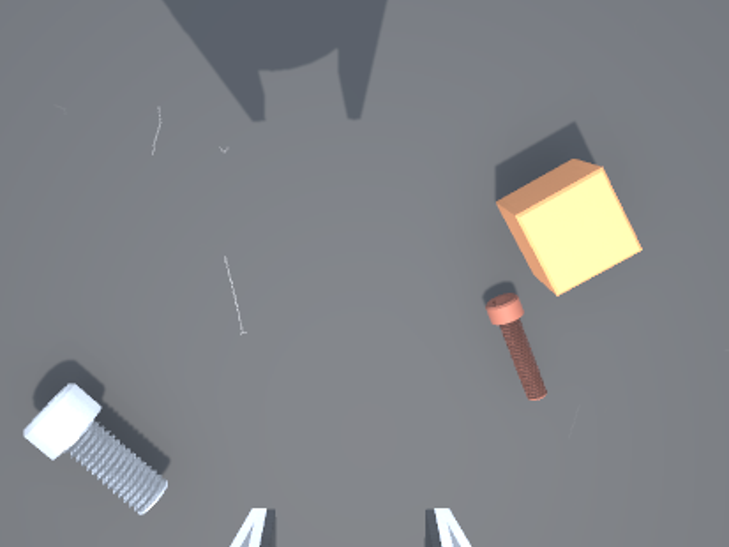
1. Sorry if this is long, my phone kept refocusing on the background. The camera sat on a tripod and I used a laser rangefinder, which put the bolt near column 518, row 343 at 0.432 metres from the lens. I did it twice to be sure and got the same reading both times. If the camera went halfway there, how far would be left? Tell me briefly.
That would be 0.216 metres.
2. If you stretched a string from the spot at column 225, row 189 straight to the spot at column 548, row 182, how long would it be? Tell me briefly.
I get 0.173 metres.
